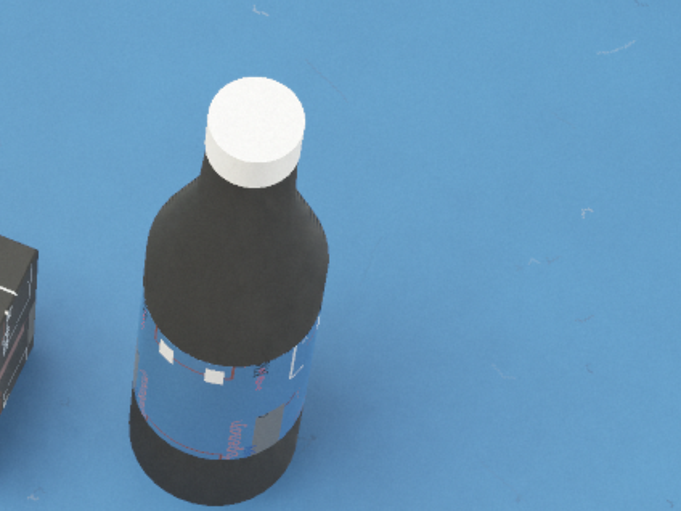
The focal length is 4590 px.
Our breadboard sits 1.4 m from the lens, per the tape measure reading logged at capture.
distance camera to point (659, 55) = 1.71 m
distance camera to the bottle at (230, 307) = 1.48 m
